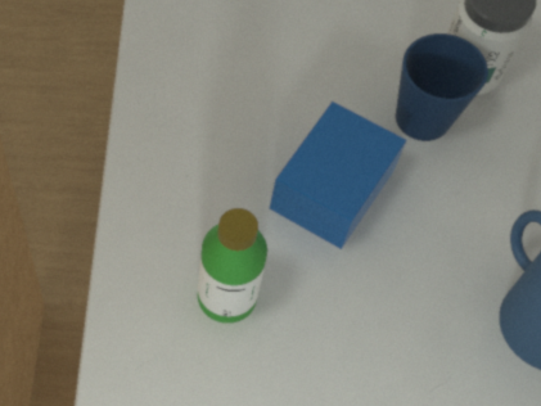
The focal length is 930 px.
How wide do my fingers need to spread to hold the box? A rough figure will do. The box: about 3 in.
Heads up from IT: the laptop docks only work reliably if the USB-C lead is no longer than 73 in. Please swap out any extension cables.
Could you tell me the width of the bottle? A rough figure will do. I'd estimate 2 in.
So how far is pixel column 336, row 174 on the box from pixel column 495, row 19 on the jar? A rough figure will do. Looks like 8 in.
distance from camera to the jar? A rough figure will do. It's about 32 in away.
